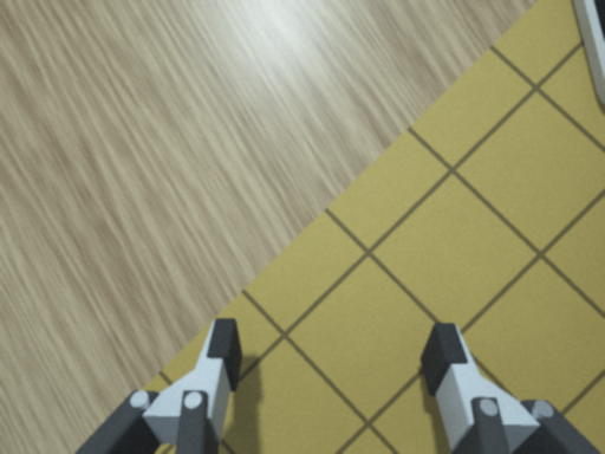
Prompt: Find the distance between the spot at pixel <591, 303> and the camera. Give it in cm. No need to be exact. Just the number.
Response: 14

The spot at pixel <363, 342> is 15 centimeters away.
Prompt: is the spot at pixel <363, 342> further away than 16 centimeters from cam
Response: No.

